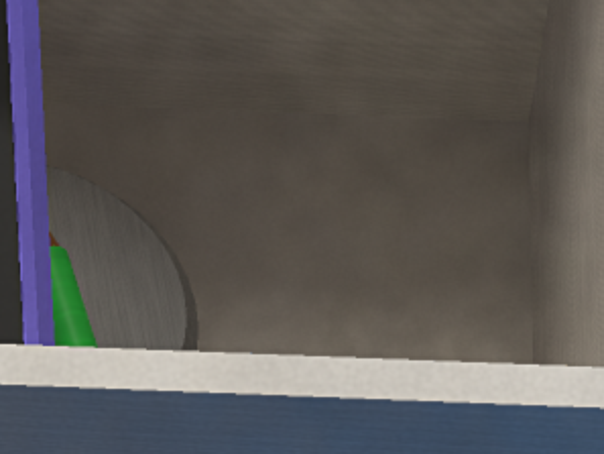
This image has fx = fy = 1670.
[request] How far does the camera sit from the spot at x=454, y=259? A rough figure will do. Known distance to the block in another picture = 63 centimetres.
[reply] 44 centimetres.
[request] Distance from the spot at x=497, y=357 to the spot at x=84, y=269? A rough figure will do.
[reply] 11 centimetres.
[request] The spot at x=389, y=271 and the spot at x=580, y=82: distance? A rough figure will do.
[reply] 11 centimetres.
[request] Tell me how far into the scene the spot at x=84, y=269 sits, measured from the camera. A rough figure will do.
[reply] 39 centimetres.
